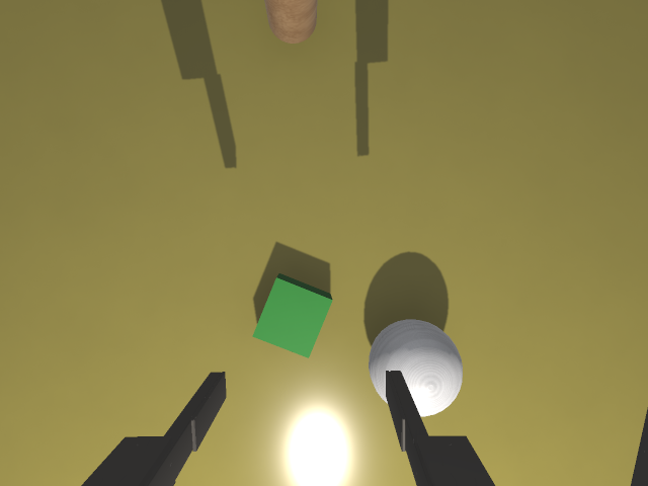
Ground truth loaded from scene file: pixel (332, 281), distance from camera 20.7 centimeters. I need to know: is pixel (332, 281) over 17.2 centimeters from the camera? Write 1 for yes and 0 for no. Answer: 1
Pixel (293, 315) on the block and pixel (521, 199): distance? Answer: 16.1 centimeters
